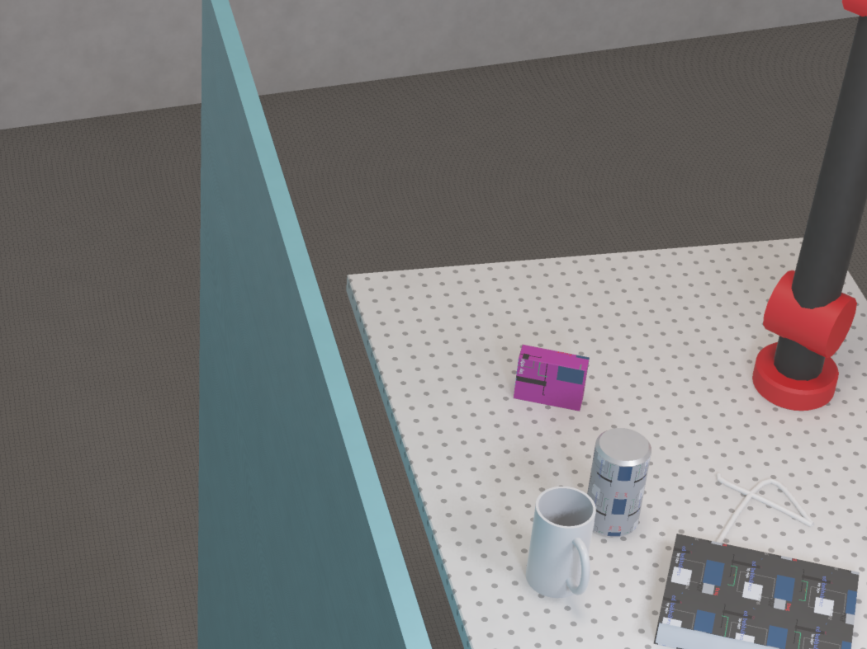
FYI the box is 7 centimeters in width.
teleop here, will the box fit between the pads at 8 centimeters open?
yes
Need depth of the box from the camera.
That's 211 centimeters.
